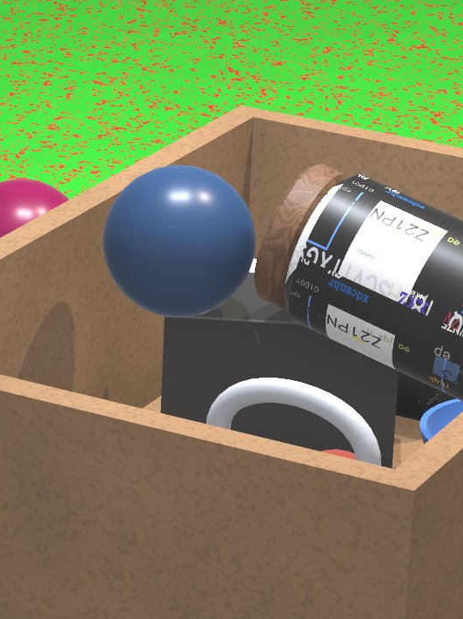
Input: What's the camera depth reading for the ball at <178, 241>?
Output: Around 1324 millimeters.
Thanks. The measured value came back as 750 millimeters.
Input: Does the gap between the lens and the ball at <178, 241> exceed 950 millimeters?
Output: No.
